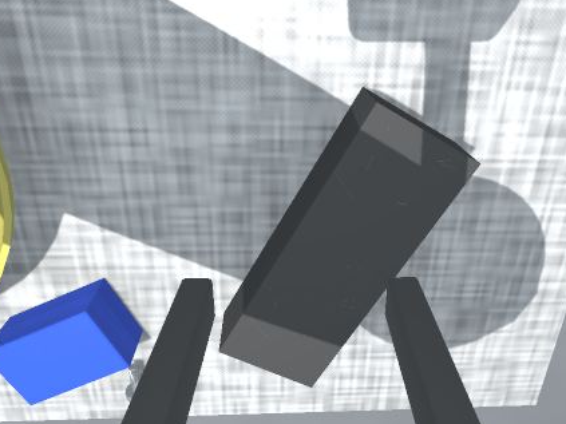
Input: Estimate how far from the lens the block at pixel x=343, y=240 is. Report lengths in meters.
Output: 0.223
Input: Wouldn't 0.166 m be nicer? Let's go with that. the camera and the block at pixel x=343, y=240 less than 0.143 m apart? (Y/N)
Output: N.
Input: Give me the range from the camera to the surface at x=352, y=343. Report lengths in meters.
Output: 0.292
